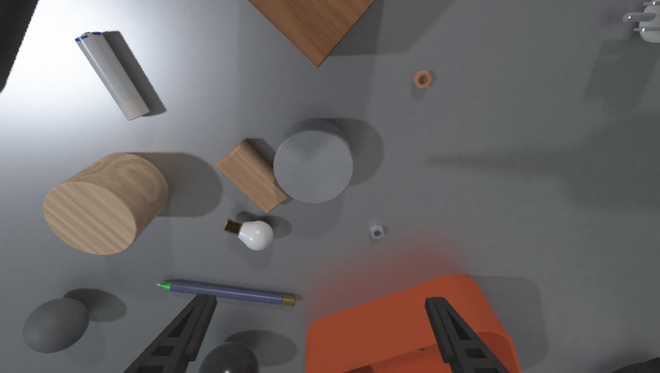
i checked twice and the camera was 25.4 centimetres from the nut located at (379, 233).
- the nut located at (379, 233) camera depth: 25.4 centimetres.
